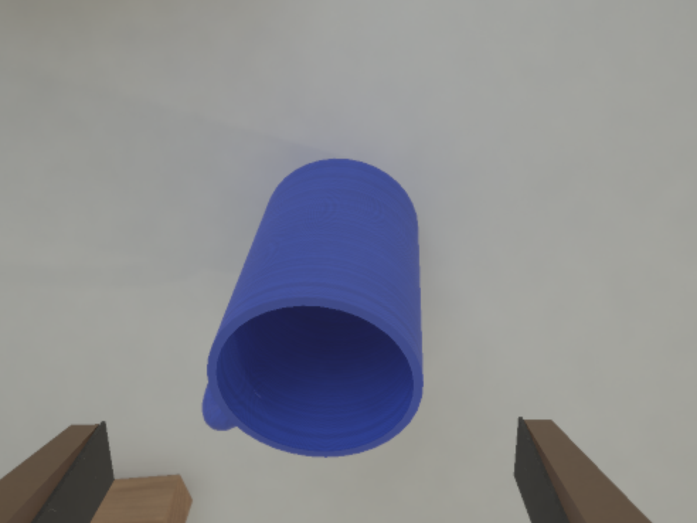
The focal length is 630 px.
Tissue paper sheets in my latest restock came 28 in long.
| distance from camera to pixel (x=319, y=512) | 15.5 in |
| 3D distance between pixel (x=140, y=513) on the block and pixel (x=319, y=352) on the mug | 7.2 in |
